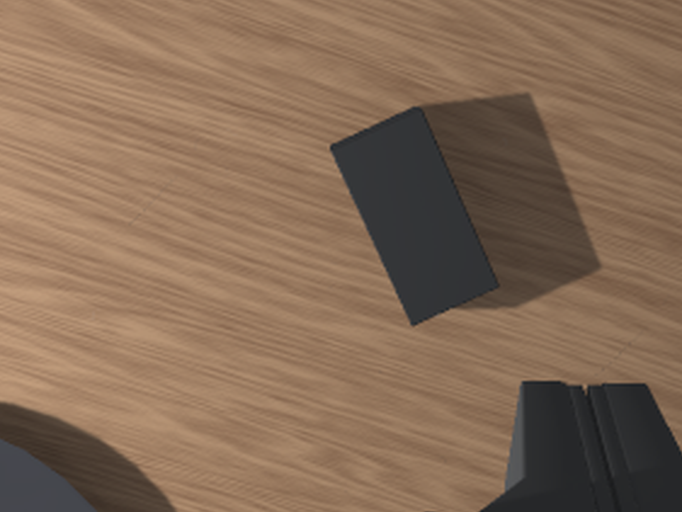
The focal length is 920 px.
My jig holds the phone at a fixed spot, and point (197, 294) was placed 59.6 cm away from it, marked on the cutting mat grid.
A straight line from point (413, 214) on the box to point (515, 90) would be 10.8 cm long.
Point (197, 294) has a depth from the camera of 59.6 cm.
